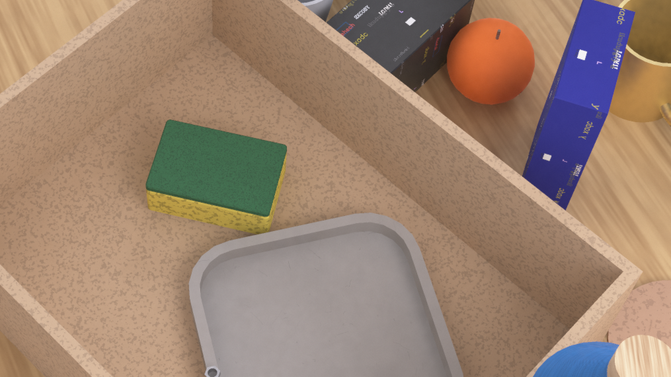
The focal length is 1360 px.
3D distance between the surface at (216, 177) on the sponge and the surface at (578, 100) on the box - 272 mm
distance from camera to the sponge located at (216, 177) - 1010 mm
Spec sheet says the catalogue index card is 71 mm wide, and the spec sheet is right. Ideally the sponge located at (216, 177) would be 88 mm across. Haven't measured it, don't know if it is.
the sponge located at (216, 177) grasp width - 97 mm
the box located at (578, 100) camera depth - 897 mm
